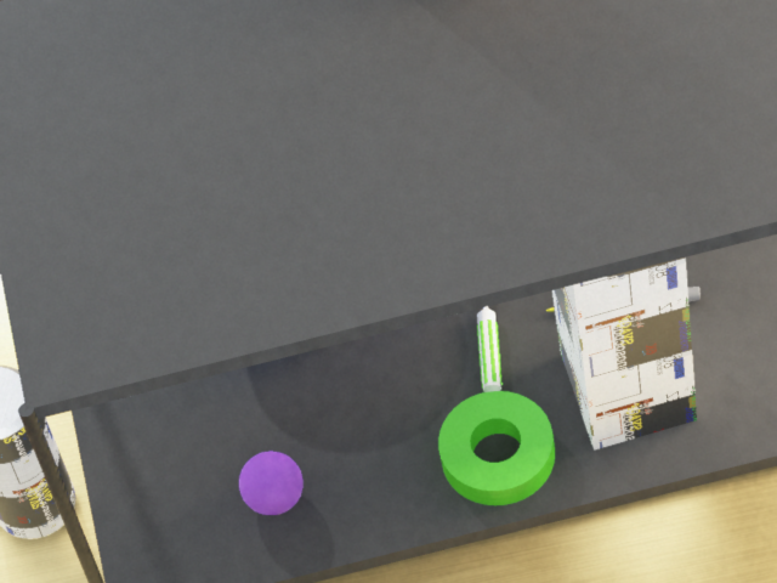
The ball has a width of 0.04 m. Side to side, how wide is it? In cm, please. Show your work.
Real span = 4.0 cm (as stated)
There's nothing to calculate: the width is 4.0 cm.
